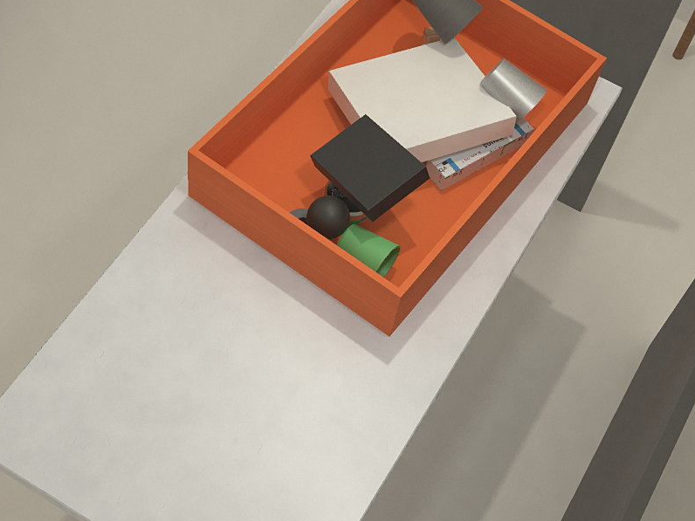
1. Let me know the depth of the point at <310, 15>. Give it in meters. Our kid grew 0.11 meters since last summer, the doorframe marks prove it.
3.13 meters.
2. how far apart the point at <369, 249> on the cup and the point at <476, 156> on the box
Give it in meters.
0.28 meters.
